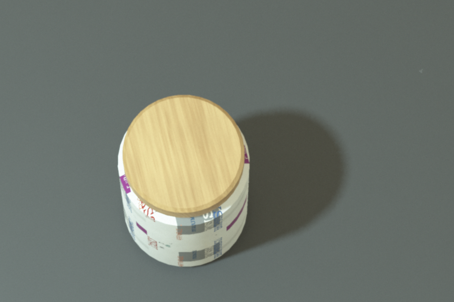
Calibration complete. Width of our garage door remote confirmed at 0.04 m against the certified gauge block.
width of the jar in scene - 0.07 m
